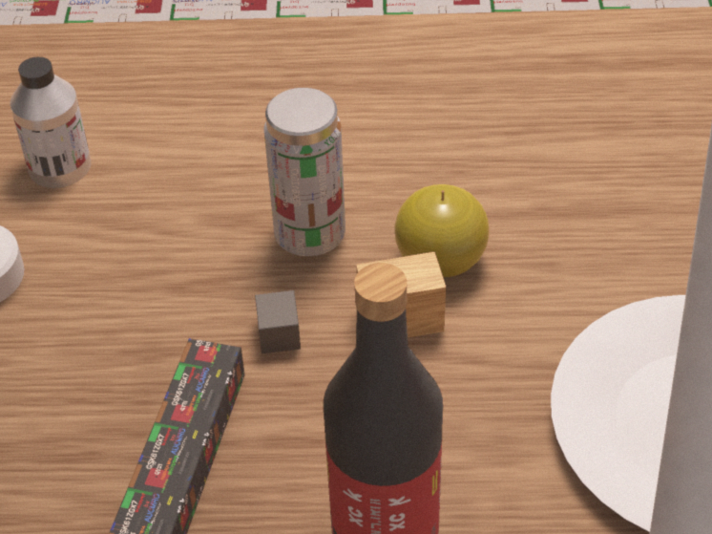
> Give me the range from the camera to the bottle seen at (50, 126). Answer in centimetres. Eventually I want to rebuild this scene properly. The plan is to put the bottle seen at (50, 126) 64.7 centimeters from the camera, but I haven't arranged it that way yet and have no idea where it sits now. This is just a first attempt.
121.4 centimeters.
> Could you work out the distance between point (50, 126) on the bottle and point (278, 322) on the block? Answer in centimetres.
29.2 centimeters.
